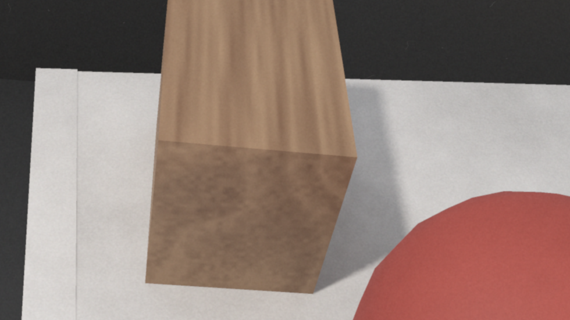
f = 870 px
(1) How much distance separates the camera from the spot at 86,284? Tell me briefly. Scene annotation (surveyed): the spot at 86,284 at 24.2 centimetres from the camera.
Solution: 24.2 centimetres.
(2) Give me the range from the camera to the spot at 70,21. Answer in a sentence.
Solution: The camera is 59.3 centimetres from the spot at 70,21.
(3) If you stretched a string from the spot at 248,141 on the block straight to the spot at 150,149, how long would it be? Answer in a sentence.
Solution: It comes to 8 centimetres.
